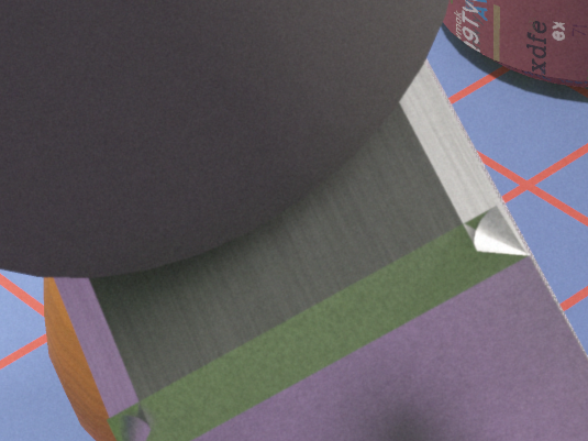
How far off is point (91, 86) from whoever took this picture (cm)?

24.6 centimeters

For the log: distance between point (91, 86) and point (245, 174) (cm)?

2 centimeters

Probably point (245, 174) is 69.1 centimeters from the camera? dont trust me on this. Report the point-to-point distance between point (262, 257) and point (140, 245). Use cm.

1.1 centimeters

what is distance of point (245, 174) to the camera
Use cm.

26 centimeters

